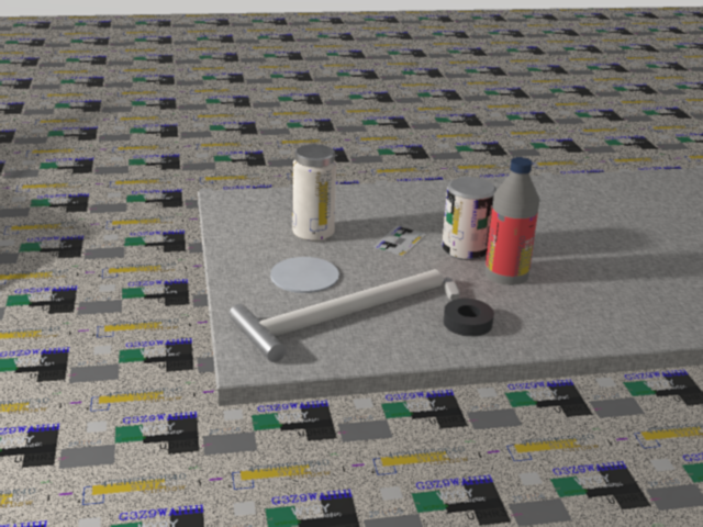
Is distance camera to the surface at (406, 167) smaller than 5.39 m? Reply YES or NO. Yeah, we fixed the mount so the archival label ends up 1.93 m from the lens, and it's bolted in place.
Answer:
YES.
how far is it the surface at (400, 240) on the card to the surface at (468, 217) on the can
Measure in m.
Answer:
Approx. 0.13 m.
